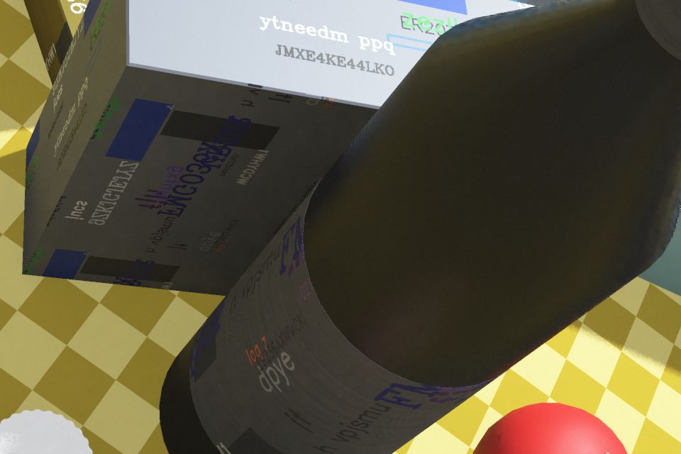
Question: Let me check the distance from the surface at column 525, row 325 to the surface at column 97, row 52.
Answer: ~184 mm

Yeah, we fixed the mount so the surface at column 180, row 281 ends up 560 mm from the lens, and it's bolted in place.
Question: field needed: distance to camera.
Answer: You said it's 560 mm.

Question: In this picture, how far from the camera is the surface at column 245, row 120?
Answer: It's 452 mm away.

